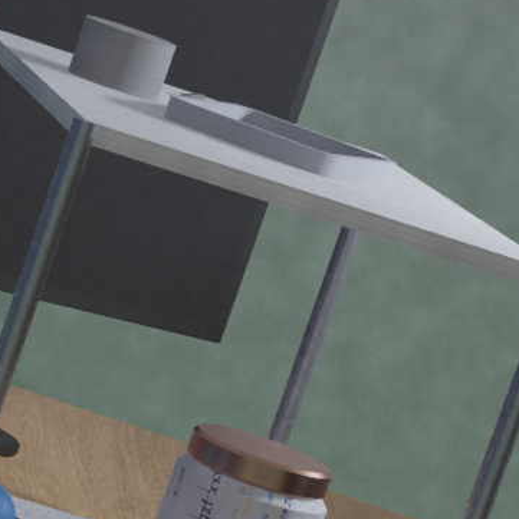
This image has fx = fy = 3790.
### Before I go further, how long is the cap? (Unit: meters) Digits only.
0.05

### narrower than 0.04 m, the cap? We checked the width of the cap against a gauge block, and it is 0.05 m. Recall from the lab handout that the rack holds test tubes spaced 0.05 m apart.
Nope

